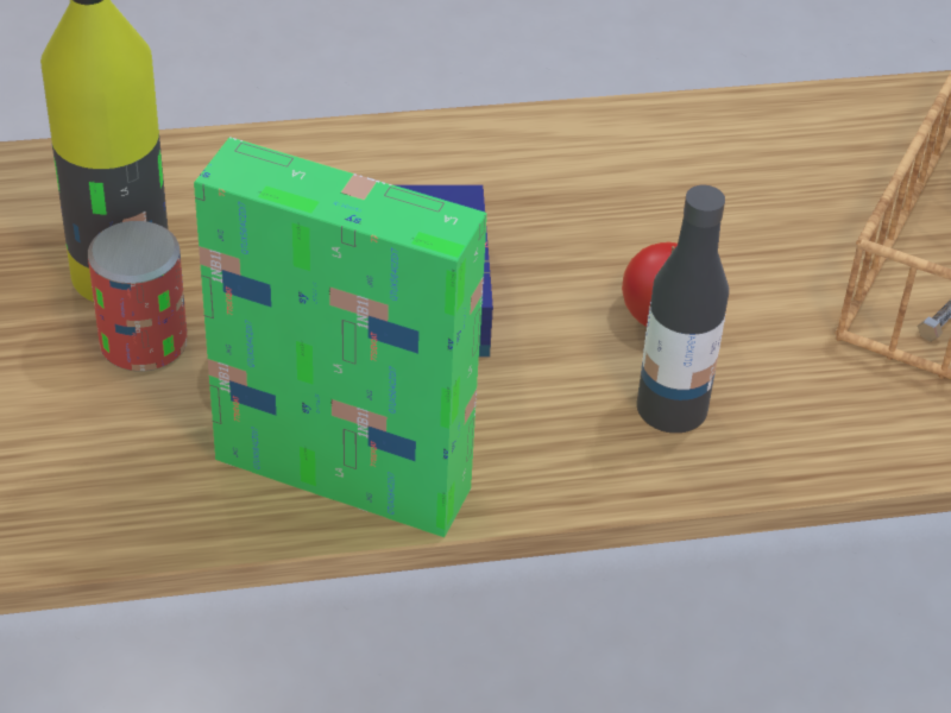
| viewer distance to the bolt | 1.75 meters |
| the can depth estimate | 1.63 meters |
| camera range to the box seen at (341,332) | 1.46 meters |
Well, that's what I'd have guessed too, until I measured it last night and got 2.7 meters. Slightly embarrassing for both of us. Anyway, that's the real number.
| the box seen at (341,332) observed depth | 2.7 meters |
